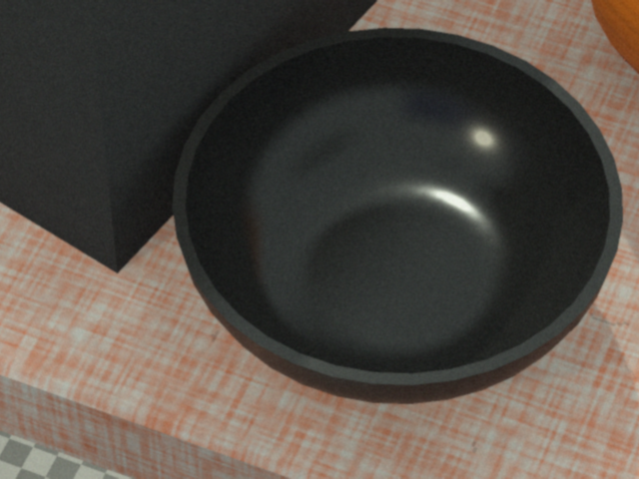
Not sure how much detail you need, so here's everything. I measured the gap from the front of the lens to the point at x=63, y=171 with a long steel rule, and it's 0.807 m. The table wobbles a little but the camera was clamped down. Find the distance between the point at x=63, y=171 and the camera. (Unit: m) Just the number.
0.807
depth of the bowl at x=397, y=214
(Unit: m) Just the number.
0.839
